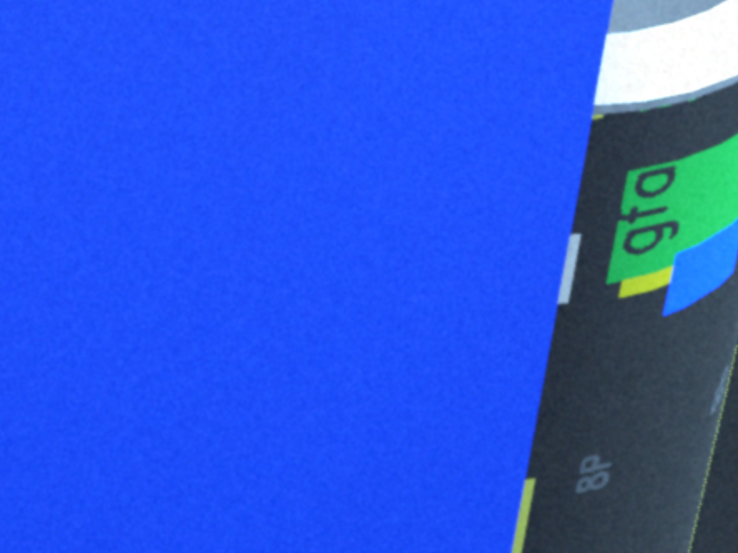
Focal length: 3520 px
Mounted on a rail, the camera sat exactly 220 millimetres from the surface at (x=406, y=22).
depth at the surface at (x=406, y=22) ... 220 millimetres
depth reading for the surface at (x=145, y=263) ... 212 millimetres
